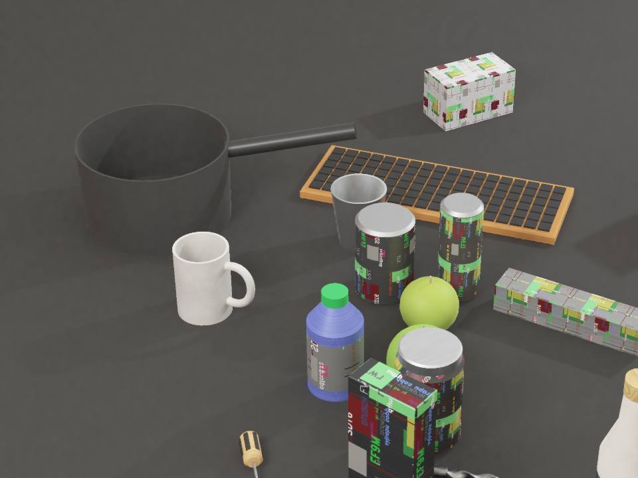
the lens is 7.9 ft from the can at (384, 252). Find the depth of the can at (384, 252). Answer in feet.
7.9 ft
